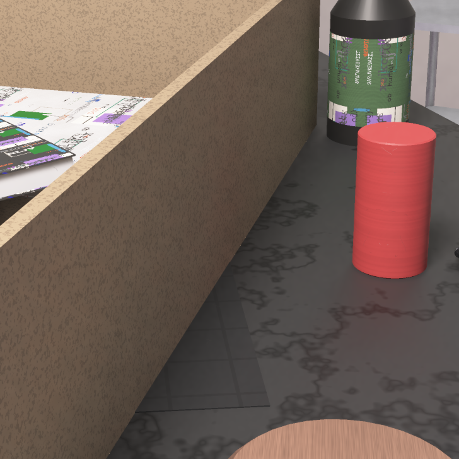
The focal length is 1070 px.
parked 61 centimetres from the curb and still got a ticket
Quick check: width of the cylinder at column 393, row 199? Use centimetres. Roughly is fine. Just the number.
4
